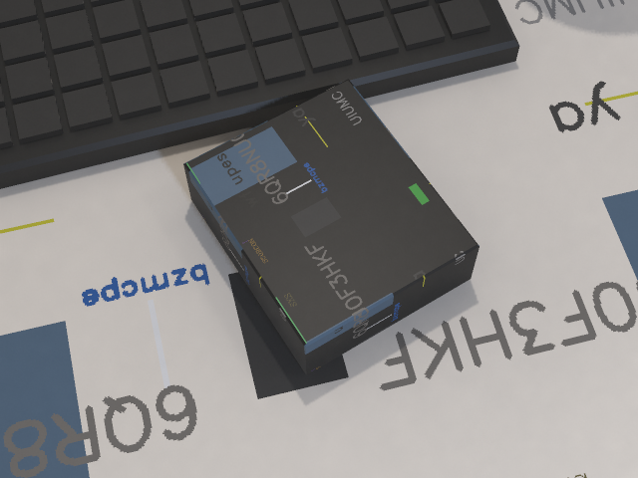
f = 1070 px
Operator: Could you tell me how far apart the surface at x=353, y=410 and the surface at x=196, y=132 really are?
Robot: Somewhere around 124mm.
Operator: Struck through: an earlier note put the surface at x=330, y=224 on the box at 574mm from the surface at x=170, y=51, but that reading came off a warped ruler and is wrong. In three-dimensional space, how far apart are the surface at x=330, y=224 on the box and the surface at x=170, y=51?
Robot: It comes to 104mm.
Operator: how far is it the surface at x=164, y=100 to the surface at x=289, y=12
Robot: Around 64mm, point to point.
